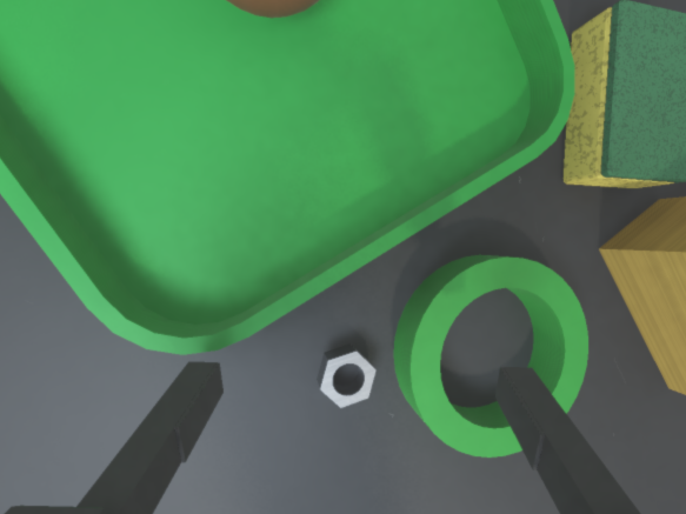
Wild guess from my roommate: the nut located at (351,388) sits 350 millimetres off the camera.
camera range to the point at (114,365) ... 168 millimetres.
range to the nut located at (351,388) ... 186 millimetres.
